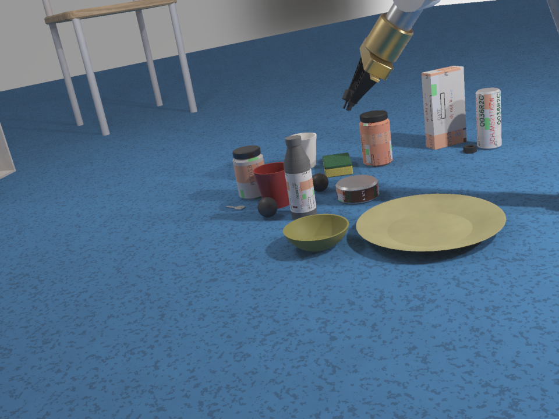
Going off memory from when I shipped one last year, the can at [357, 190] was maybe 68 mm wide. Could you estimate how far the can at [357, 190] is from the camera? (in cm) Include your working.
True size ~ 8.3 cm
Opposite edges: (336, 191), (378, 187)
Apparent size = sqrt((378 - 336)**2 + (191 - 187)**2) = 42 px
Focal length ~ 580 px
Distance = focal length * true size / apparent size = 580 * 8.3 / 42 = 114.6 cm
